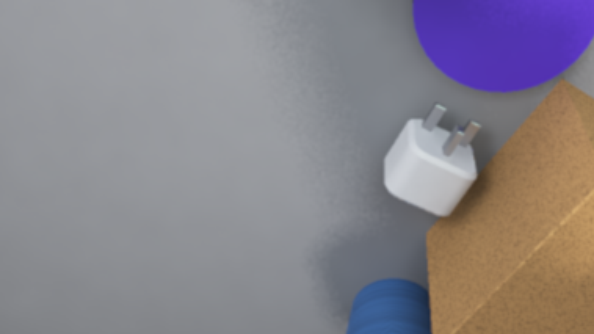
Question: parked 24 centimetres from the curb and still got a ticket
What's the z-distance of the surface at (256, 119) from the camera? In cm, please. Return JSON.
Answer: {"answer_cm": 42.6}

